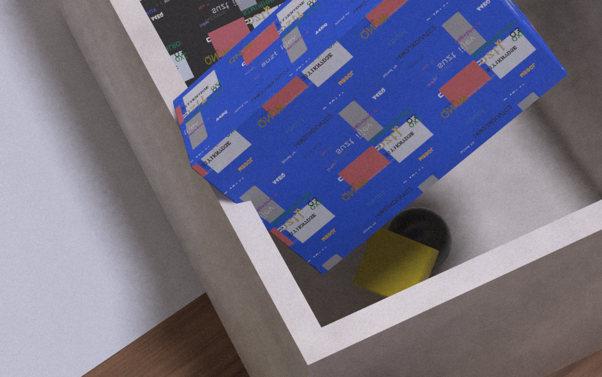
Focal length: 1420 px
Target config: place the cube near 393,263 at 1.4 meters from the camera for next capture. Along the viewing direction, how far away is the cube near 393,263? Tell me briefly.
About 0.79 meters.
